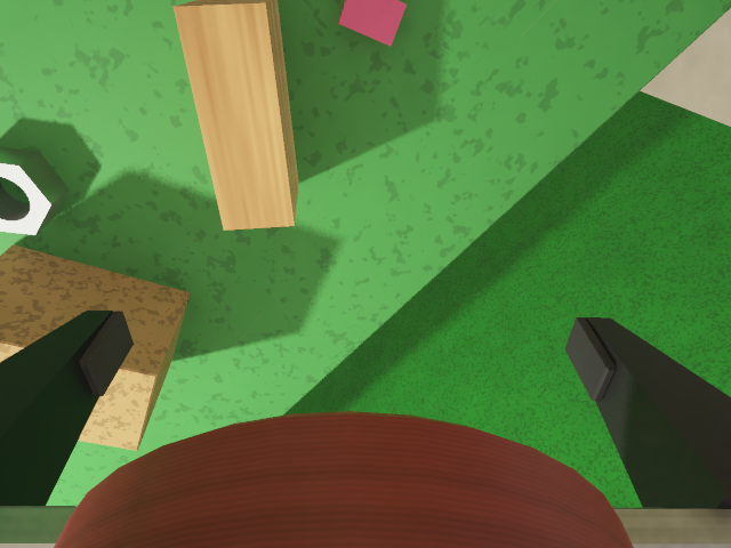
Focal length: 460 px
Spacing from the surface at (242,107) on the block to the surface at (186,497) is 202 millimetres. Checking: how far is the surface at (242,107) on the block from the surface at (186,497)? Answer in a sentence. In the real scene, the surface at (242,107) on the block and the surface at (186,497) are separated by 202 millimetres, point to point.
